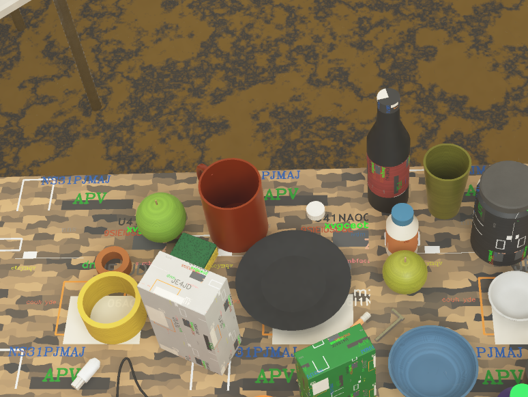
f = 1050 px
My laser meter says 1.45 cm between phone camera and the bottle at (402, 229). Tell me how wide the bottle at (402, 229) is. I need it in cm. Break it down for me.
1.45 cm can't be right, so I'll go by the picture.
Depth ≈ 145.0 cm
Opposite edges: (386, 229), (417, 229)
Apparent span = 417 - 386 = 31 px
Physical span = depth · apparent span / focal length = 145.0 · 31 / 1050 = 4.3 cm
